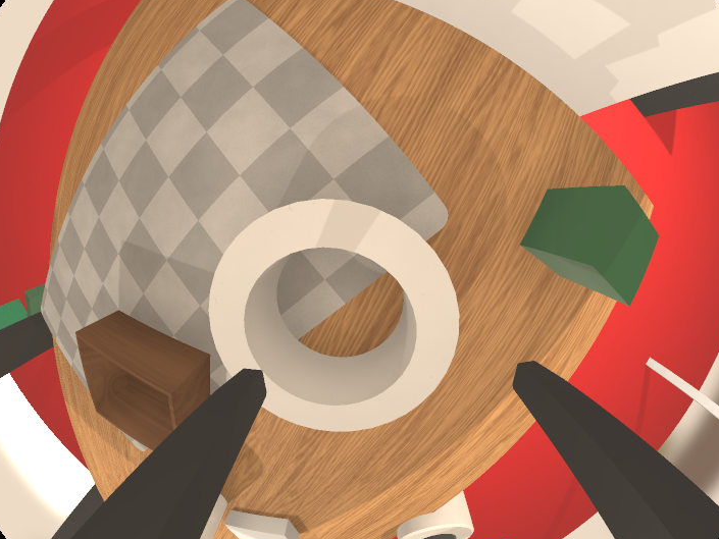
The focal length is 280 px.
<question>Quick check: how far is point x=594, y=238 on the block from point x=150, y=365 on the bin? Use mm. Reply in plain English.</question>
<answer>The 3D distance between point x=594, y=238 on the block and point x=150, y=365 on the bin comes to 254 millimeters.</answer>
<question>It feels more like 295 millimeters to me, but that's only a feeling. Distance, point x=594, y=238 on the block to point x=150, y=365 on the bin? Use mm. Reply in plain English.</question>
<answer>The distance from point x=594, y=238 on the block to point x=150, y=365 on the bin is 254 millimeters.</answer>
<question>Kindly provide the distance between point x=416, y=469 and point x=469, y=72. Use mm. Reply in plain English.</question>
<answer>In the real scene, point x=416, y=469 and point x=469, y=72 are separated by 302 millimeters, point to point.</answer>
